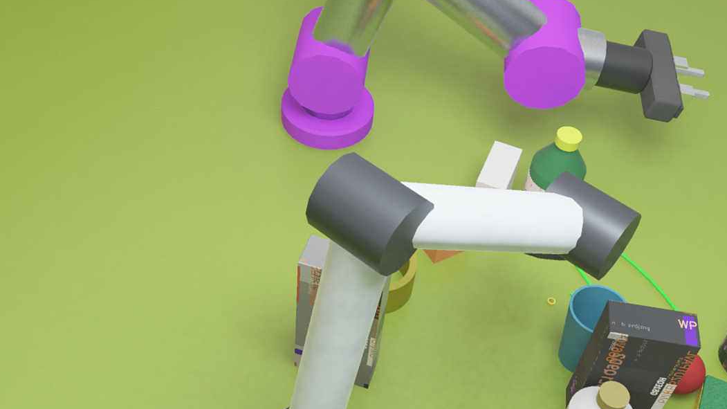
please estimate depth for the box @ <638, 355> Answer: About 0.917 m
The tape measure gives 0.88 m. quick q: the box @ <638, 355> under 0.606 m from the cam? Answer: No
